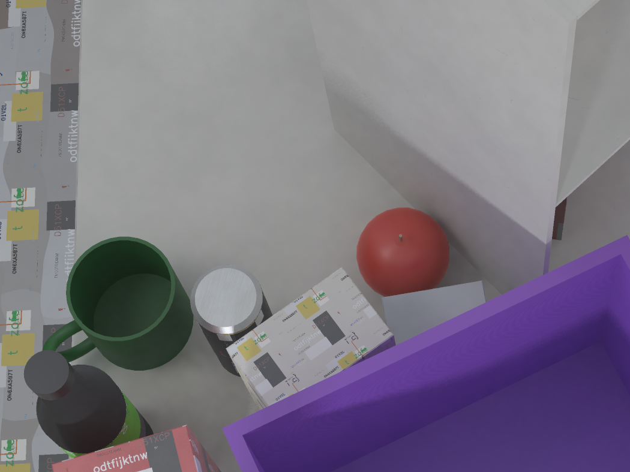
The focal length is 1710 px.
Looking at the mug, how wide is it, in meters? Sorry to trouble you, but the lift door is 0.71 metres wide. Approx. 0.108 metres.
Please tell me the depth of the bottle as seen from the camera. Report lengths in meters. Approx. 1.171 metres.
